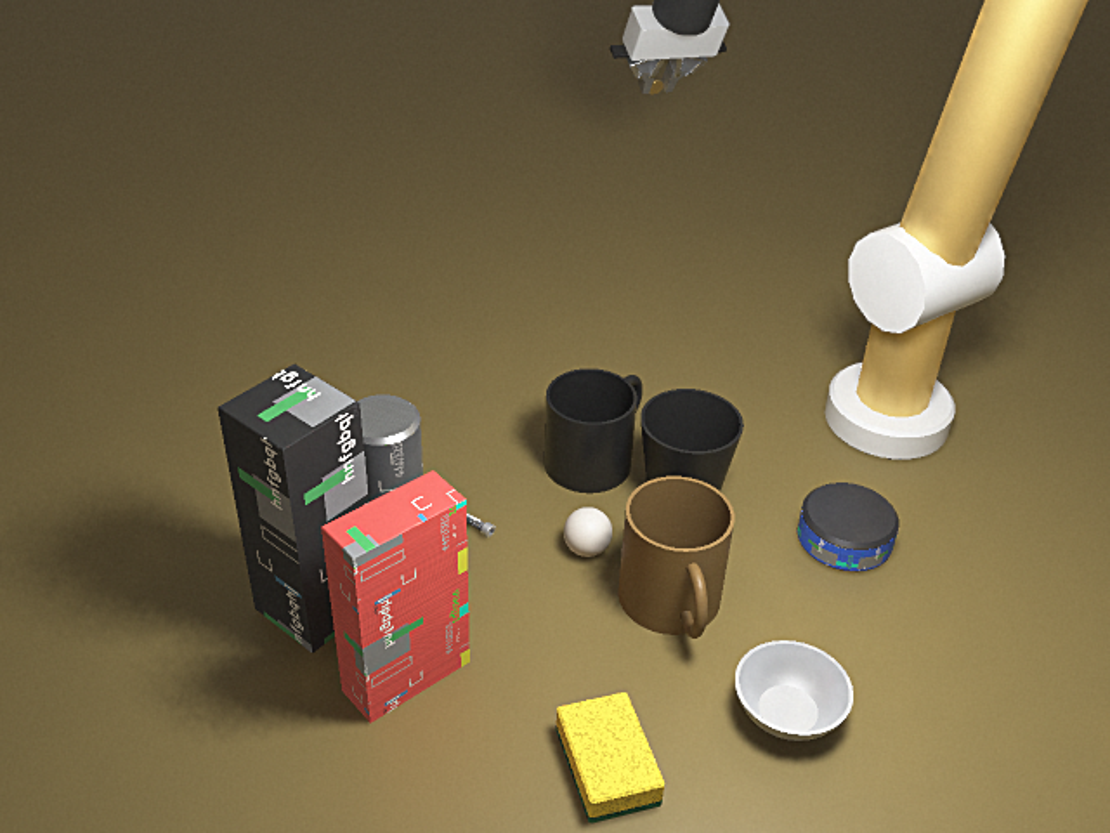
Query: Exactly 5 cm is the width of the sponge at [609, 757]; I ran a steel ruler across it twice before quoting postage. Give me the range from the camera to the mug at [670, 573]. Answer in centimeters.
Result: 81 cm.
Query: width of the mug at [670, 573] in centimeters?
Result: 7 cm.
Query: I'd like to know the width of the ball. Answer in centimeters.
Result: 3.4 cm.
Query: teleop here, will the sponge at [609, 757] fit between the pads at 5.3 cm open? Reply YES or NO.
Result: YES.
